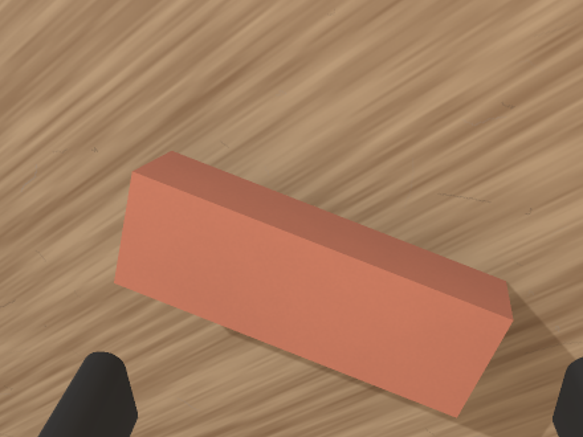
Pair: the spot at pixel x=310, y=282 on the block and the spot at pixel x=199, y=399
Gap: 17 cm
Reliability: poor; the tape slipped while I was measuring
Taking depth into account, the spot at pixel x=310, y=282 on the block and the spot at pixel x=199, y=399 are 7 cm apart.
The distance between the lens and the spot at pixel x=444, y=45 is 12 cm.
